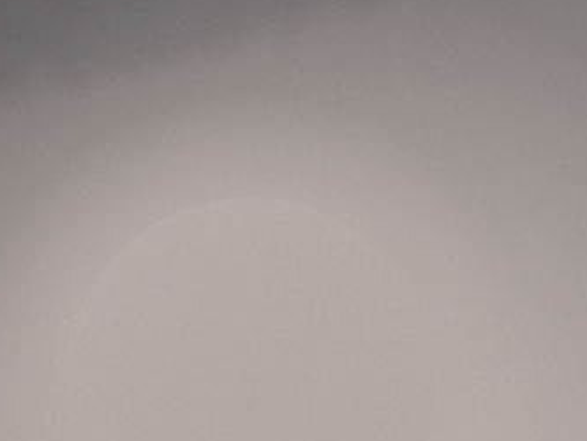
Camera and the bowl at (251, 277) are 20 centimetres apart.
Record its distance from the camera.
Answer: 20 centimetres.
